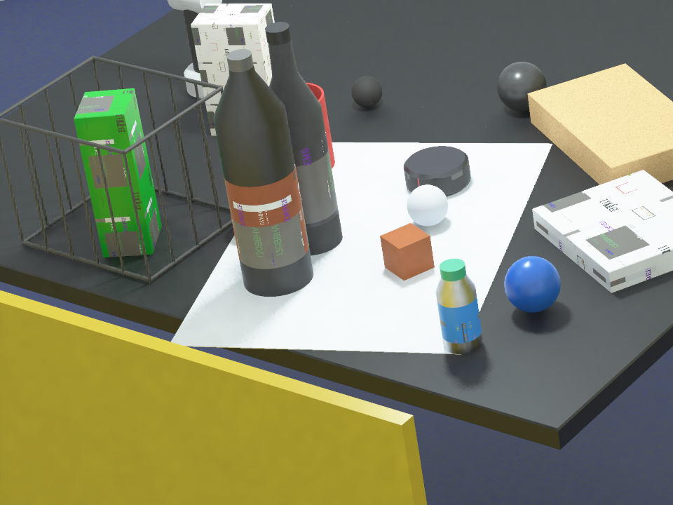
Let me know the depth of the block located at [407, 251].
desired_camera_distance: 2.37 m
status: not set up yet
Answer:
Around 3.4 m
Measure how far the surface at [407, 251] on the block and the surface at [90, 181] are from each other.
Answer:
Around 0.42 m
